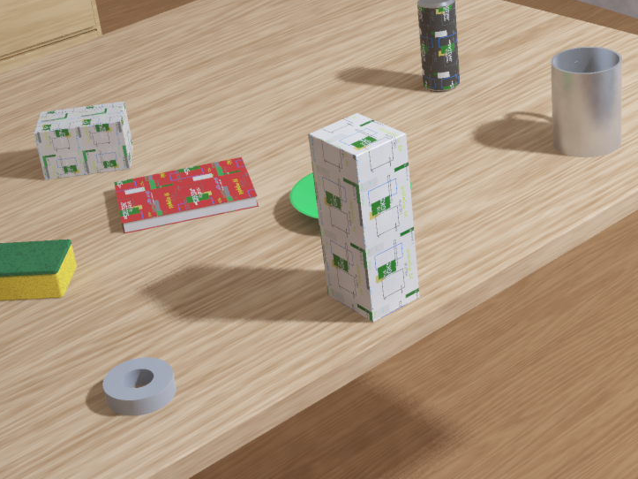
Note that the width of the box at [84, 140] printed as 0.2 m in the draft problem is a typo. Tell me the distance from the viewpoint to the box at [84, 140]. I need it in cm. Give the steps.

Physical span ~ 12.5 cm
Endpoints: (37, 146), (130, 134)
Span in pixels = sqrt((130 - 37)**2 + (146 - 134)**2) = 94 px
Focal length ~ 1270 px
Distance = focal length * physical span / span in pixels = 1270 * 12.5 / 94 = 168.9 cm
